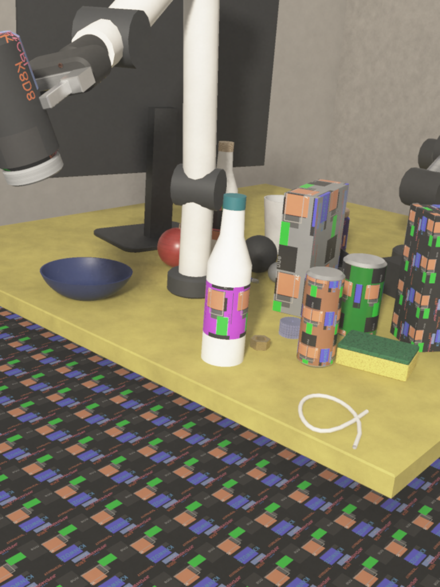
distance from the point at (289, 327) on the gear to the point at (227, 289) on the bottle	18 centimeters
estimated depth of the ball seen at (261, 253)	135.1 centimeters
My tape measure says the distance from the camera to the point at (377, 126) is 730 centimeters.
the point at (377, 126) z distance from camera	730 centimeters
